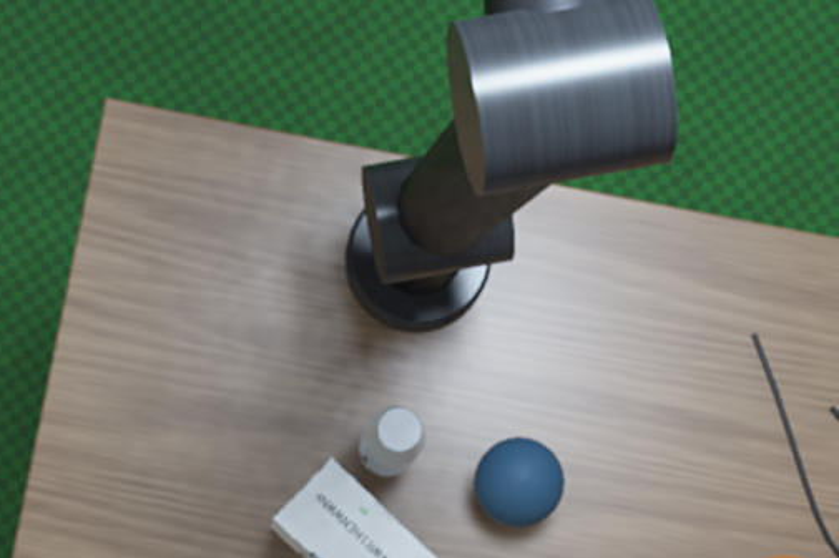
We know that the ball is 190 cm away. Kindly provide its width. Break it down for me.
Depth ≈ 190.0 cm, as given
Opposite edges: (487, 450), (551, 514)
Size in the image = √((551 - 487)² + (514 - 450)²) = 91 px
Focal length ≈ 2410 px
True size = depth × size in the image / focal length = 190.0 × 91 / 2410 = 7.2 cm
